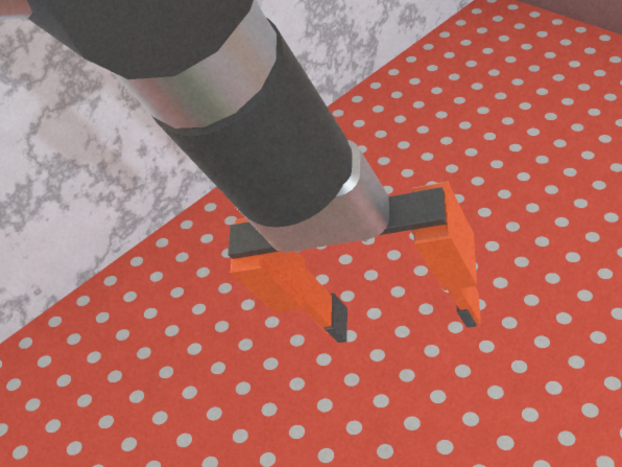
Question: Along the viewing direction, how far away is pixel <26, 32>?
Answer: 0.729m

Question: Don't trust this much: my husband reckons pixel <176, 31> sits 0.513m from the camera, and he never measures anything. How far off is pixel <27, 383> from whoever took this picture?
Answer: 0.819m

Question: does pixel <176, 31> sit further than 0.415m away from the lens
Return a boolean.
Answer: false

